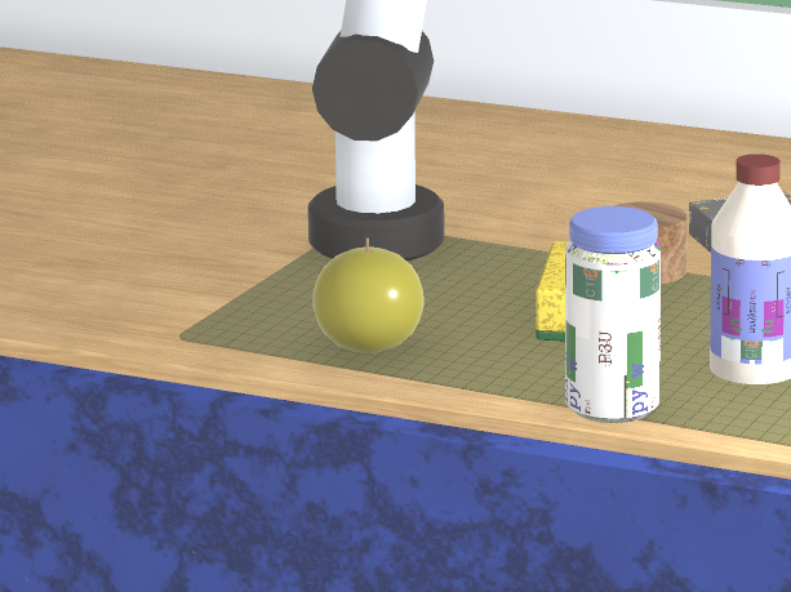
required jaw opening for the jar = 0.06 m
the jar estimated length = 0.14 m
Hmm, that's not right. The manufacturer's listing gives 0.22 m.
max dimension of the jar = 0.22 m
